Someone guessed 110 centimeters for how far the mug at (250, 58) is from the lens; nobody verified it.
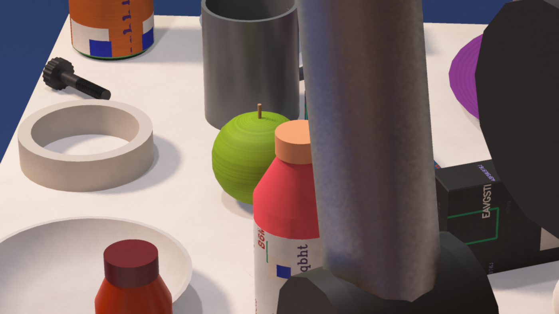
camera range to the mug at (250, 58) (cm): 133.9
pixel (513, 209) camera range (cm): 118.1
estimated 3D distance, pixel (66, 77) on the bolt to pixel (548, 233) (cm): 41.3
